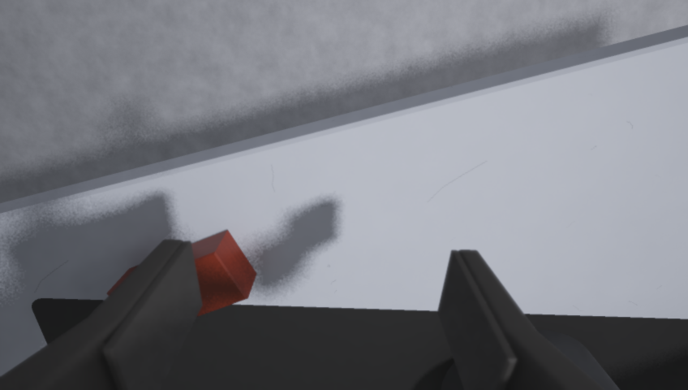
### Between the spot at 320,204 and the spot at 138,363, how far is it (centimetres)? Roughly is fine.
about 11 cm

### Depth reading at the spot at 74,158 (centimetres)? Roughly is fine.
about 95 cm

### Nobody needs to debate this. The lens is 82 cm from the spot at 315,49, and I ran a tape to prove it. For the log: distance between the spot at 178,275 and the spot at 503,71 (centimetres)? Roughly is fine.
about 95 cm

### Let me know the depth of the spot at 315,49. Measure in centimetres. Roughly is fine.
82 cm

